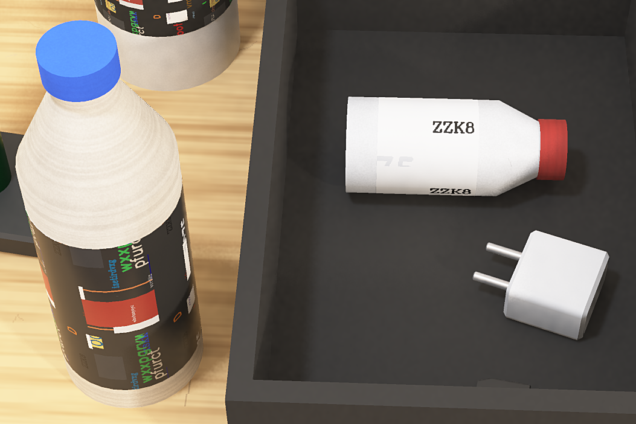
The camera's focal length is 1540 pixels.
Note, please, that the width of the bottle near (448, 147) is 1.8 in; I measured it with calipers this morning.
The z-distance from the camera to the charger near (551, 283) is 27.5 in.
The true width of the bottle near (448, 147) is 1.8 in.
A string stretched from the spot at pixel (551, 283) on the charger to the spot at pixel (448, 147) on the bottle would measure 3.3 in.
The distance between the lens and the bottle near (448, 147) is 28.6 in.
